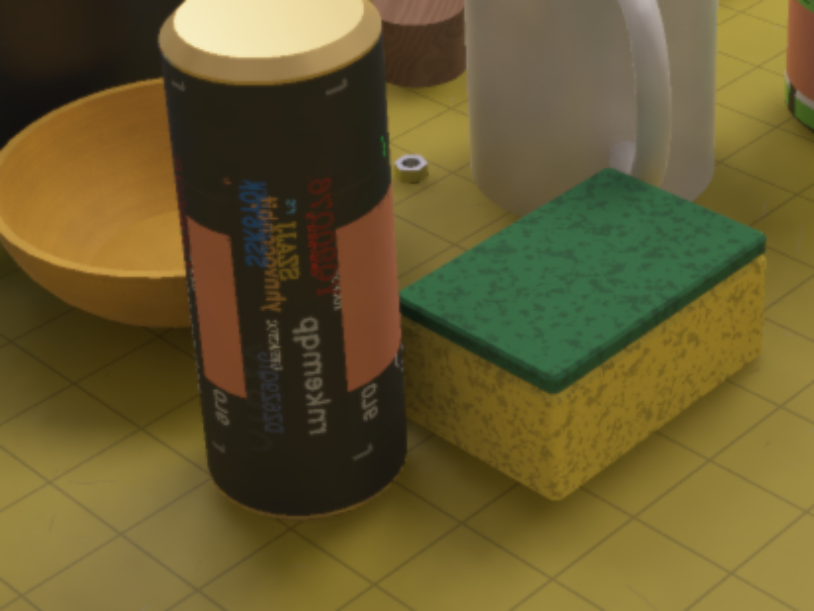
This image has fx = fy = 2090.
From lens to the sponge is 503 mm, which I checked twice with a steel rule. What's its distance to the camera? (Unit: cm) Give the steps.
Distance = 50.3 cm (your figure)
Answer: 50.3 cm
